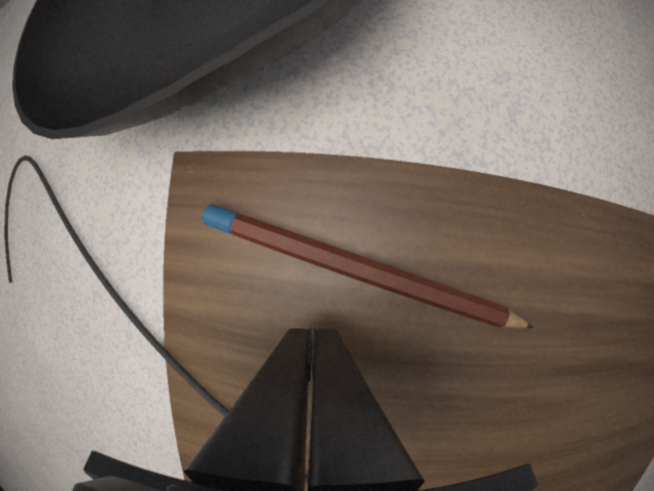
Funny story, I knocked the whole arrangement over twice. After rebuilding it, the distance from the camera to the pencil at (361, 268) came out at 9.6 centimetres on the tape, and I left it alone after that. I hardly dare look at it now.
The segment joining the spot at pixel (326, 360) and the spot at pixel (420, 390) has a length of 5.6 centimetres.
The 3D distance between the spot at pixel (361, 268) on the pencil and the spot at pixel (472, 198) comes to 4.7 centimetres.
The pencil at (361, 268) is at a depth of 9.6 centimetres.
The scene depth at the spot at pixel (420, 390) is 10.3 centimetres.
